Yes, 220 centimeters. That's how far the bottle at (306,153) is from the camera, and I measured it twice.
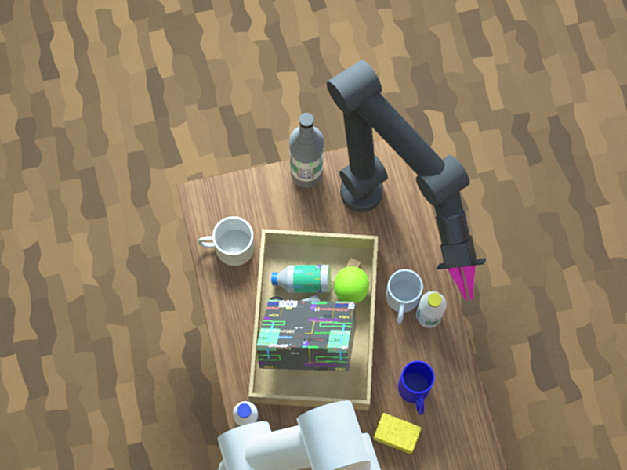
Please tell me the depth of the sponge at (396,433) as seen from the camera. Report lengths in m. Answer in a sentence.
In camera coordinates, the sponge at (396,433) has a depth of 2.16 metres.

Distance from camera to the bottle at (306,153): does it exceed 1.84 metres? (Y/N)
Y

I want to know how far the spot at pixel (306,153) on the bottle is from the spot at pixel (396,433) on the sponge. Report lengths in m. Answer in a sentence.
Between the spot at pixel (306,153) on the bottle and the spot at pixel (396,433) on the sponge, the distance is 0.54 metres.

